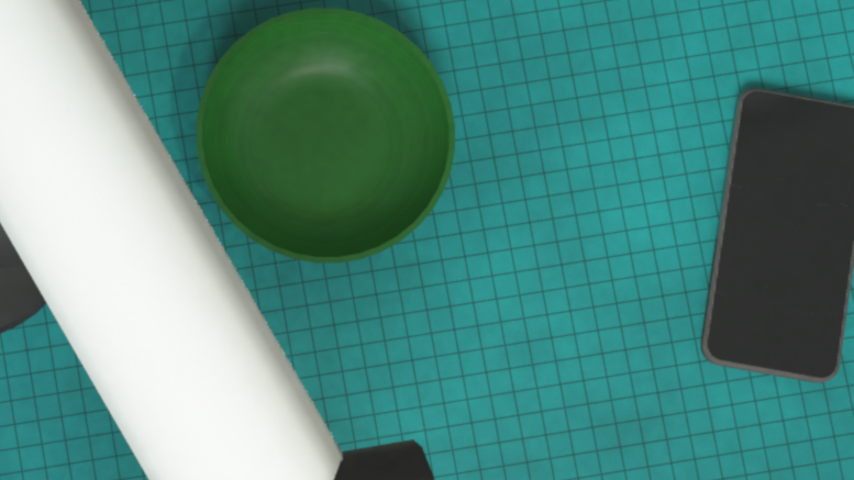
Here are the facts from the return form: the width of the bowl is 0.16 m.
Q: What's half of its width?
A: 0.08 m
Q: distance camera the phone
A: around 1.69 m
